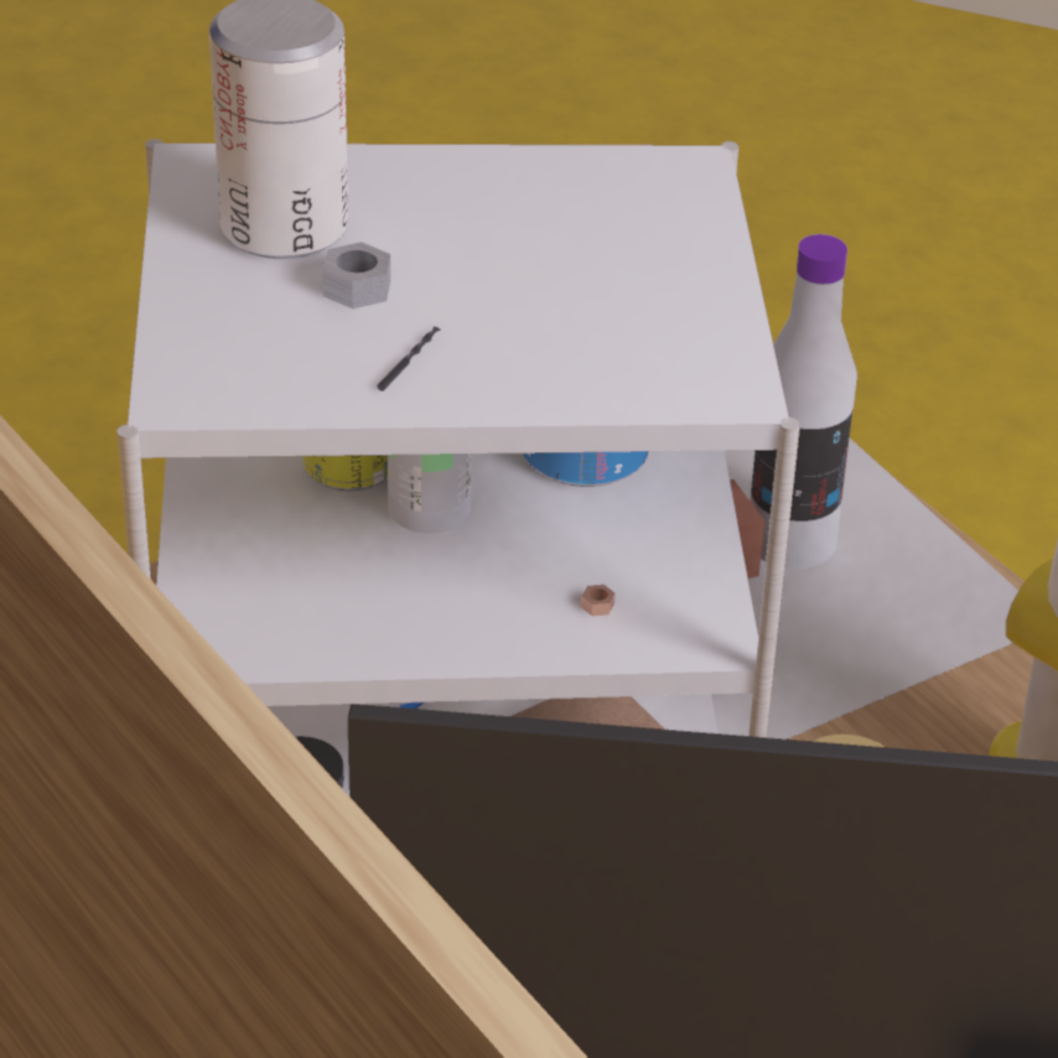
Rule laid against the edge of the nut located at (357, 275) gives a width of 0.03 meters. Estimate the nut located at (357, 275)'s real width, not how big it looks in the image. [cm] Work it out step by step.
Actual size = 3.0 cm (as stated)
No estimate is needed, so the answer is 3.0 cm.
